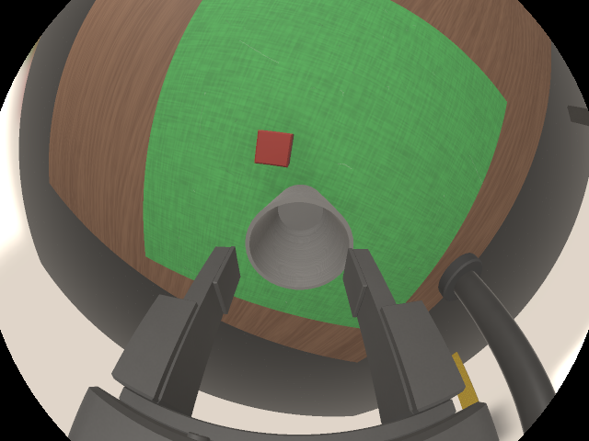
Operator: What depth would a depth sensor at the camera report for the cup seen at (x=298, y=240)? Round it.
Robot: 20 centimetres
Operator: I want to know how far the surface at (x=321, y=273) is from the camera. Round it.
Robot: 15 centimetres
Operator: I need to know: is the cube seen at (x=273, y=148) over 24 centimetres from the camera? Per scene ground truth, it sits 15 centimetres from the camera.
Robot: no
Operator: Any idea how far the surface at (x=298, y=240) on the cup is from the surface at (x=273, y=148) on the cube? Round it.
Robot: 9 centimetres
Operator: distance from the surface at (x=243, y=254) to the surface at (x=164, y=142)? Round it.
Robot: 16 centimetres
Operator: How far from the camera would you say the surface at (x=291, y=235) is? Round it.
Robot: 20 centimetres
